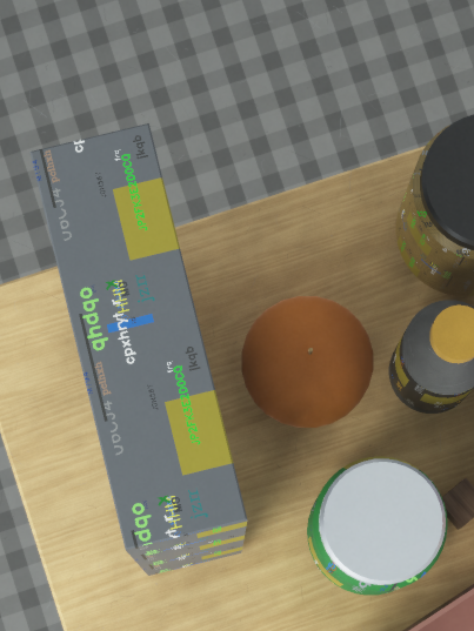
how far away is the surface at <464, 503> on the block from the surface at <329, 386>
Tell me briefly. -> Estimated: 114 millimeters.
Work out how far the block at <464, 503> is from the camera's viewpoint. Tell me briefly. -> Depth: 1178 millimeters.
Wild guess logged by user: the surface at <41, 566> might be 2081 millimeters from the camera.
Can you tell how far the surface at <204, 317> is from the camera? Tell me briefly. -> Looks like 1218 millimeters.
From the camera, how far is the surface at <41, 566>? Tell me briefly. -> About 2082 millimeters from the camera.
